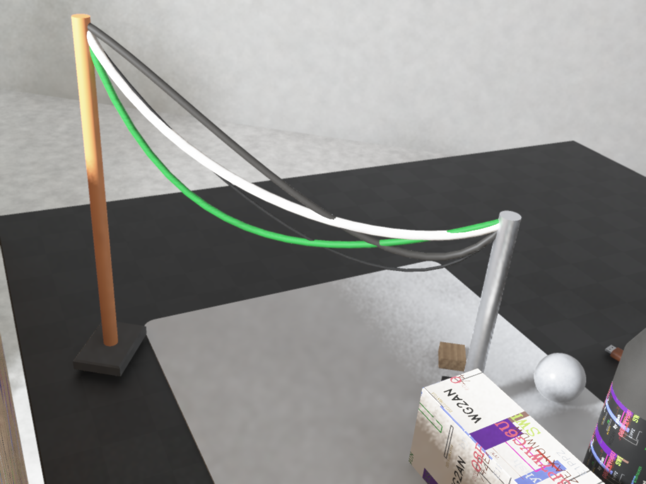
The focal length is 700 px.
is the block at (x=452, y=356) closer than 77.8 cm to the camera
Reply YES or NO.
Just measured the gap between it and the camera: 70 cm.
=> YES.
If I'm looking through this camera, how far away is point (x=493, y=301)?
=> 58.7 cm.
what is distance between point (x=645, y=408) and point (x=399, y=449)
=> 21.1 cm.
